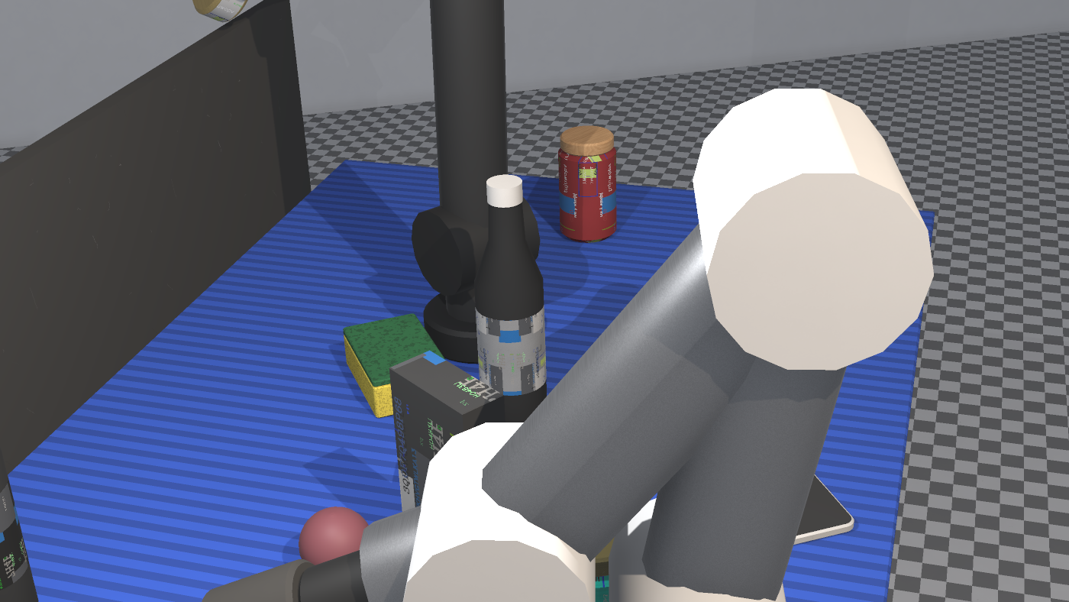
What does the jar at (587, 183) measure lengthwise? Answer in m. 0.131
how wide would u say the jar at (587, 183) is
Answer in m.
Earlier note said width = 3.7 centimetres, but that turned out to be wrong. 0.063
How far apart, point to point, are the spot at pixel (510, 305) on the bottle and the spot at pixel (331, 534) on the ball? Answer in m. 0.26
